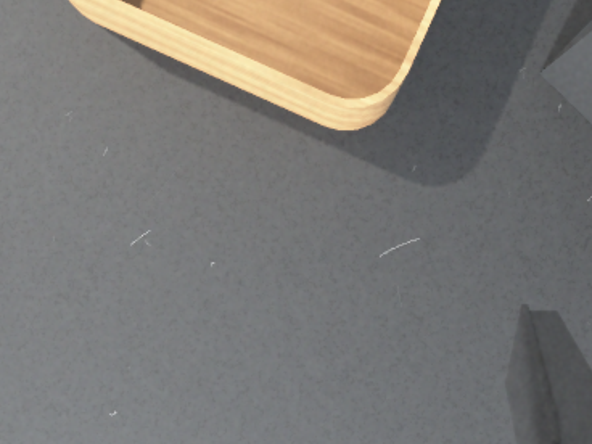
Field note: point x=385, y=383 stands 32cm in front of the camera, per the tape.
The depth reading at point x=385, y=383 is 32cm.
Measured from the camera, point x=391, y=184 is 32cm away.
